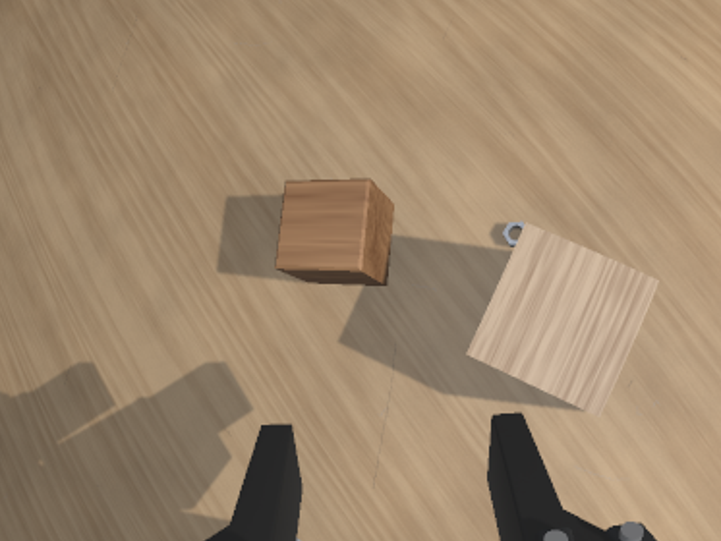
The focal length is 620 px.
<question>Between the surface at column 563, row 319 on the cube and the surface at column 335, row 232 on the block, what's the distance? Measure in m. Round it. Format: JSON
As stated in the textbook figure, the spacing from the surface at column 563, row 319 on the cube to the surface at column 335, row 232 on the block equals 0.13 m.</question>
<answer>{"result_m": 0.13}</answer>
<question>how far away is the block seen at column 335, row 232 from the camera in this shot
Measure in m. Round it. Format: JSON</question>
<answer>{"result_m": 0.33}</answer>
